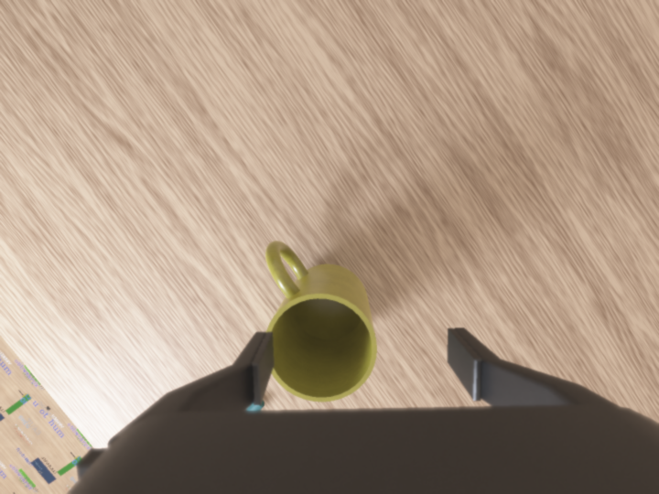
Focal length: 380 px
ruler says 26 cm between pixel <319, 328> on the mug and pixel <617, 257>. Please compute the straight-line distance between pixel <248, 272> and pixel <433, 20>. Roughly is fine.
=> 26 cm.
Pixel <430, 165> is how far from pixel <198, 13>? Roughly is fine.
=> 23 cm.
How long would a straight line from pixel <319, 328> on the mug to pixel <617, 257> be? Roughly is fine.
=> 26 cm.
